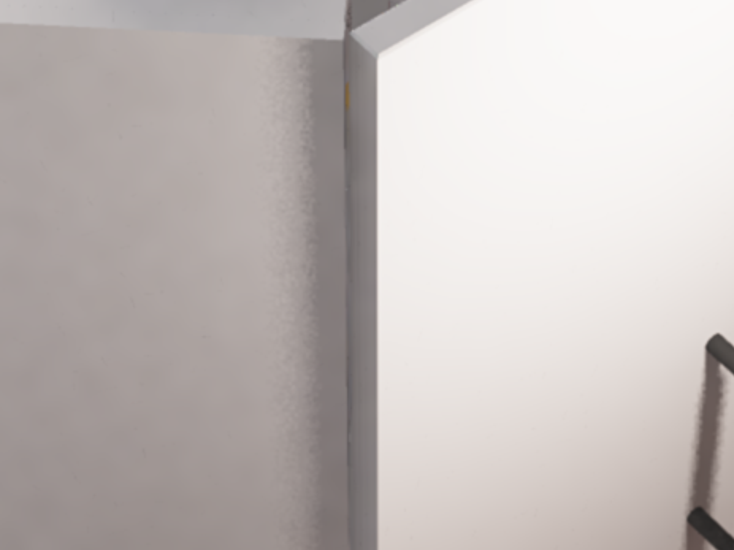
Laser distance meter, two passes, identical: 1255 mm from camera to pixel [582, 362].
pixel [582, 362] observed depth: 1255 mm
